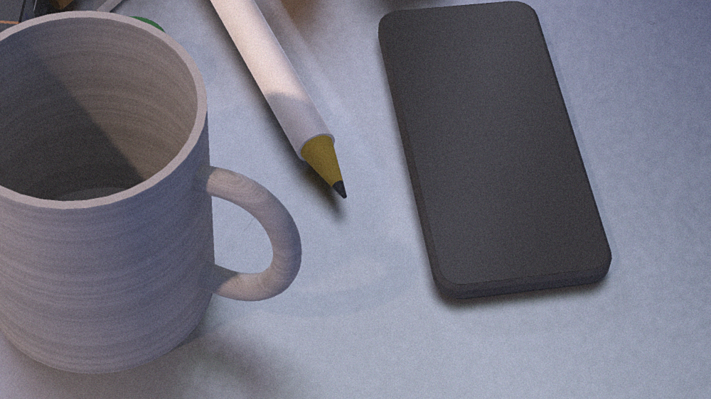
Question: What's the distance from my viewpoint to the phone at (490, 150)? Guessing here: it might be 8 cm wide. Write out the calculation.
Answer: True span ≈ 7.1 cm
Edges: (407, 166), (572, 128)
Span in pixels = √((572 − 407)² + (166 − 128)²) = 169 px
Focal length ≈ 1580 px
Distance from the camera = focal length × true span ÷ span in pixels = 1580 × 7.1 ÷ 169 = 66.4 cm
